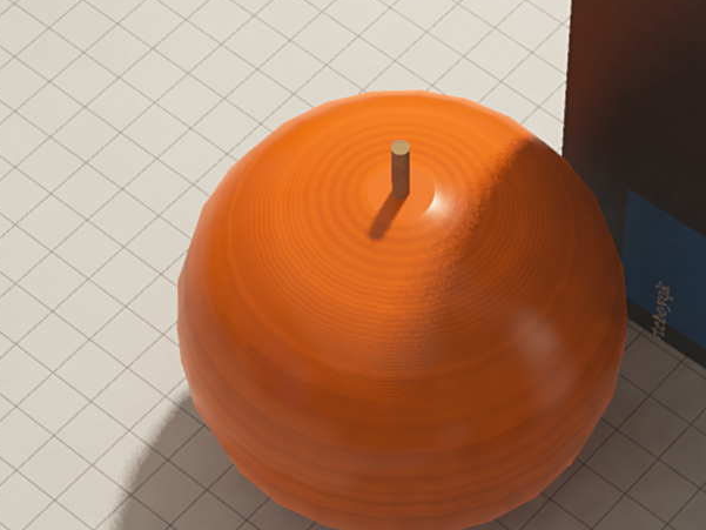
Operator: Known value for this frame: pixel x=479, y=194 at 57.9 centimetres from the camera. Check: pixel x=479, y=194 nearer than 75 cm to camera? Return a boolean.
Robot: true
